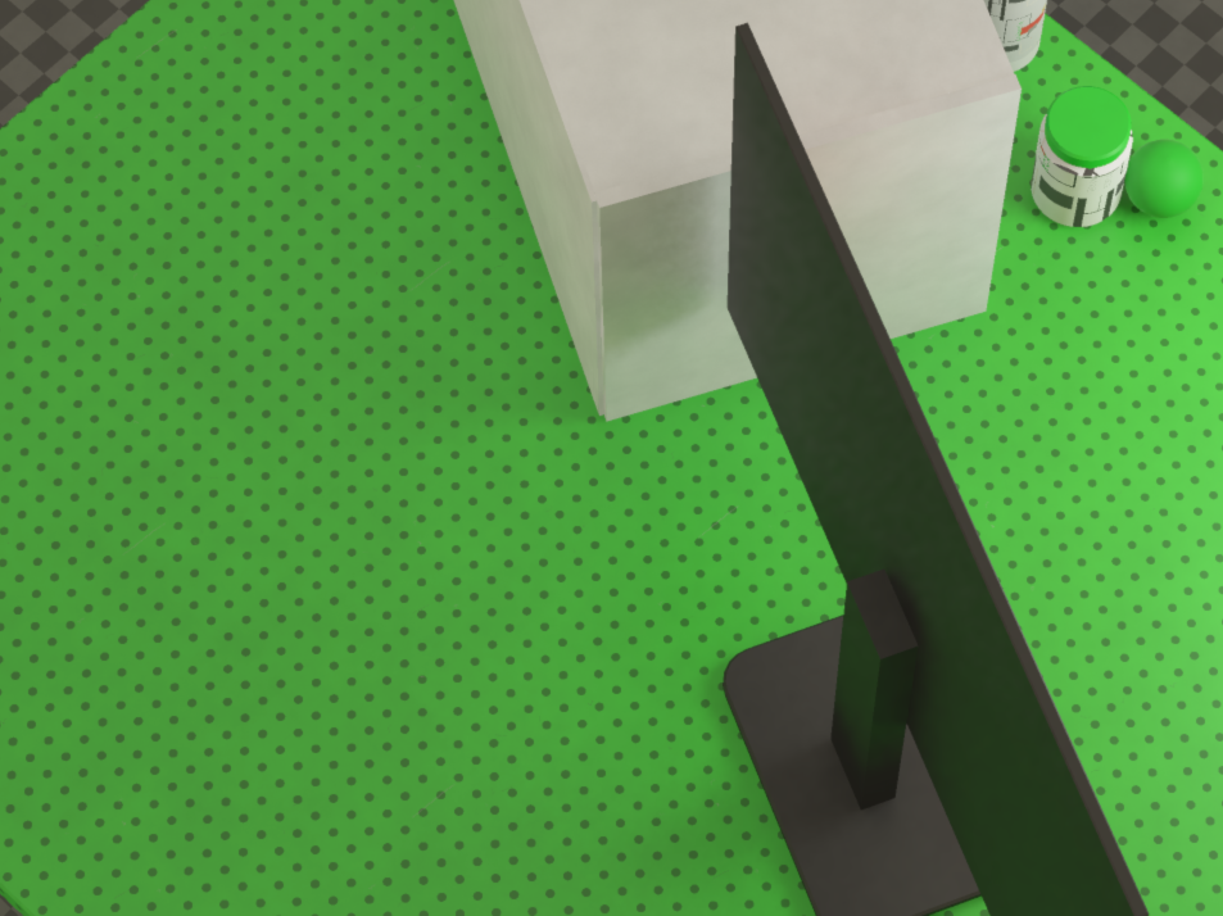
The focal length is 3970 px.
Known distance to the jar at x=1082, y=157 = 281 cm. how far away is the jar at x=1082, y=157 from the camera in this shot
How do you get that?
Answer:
Depth ~ 281.0 cm, as given
Answer: 281.0 cm
